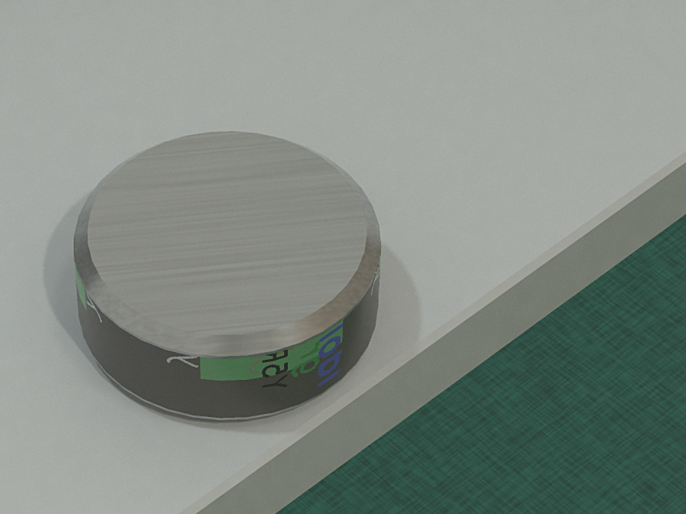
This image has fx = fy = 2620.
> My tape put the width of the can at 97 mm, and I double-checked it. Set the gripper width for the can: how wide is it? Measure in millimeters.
97 mm
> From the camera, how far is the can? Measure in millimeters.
832 mm
